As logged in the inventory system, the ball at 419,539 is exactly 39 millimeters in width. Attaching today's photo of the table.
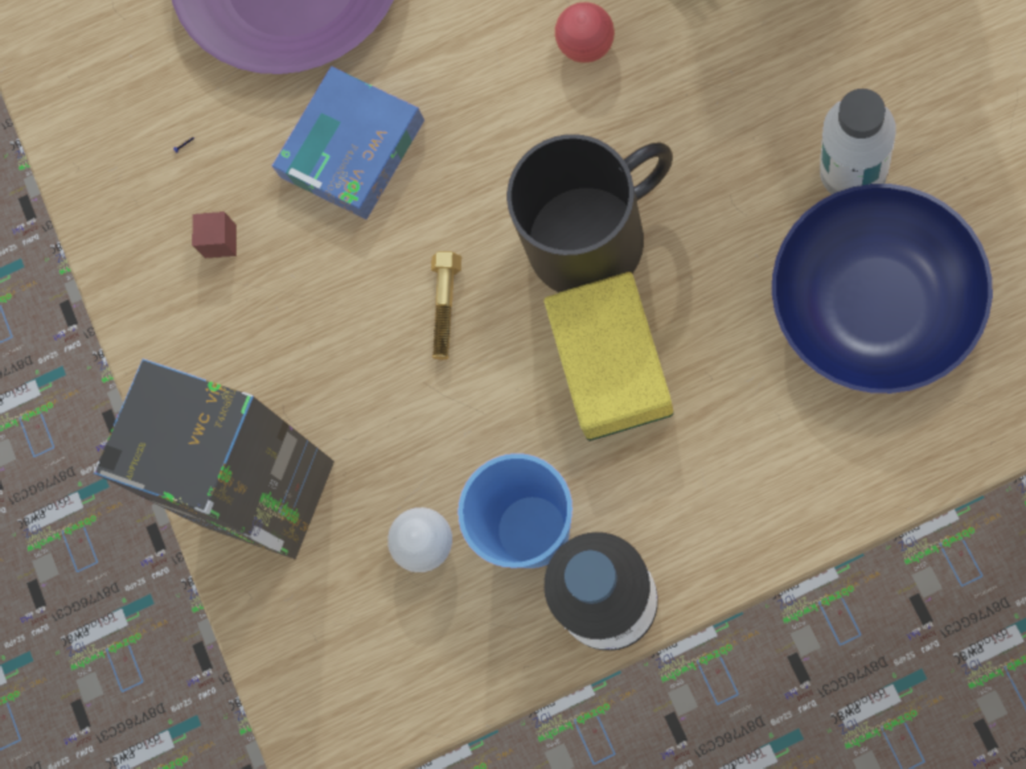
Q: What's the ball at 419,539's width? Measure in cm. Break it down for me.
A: Real size = 3.9 cm (given)
So the width is 3.9 cm.
